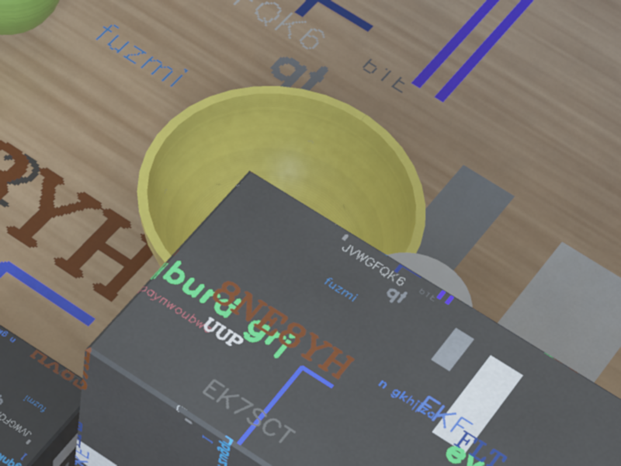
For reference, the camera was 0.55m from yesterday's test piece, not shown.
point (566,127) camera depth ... 0.76m
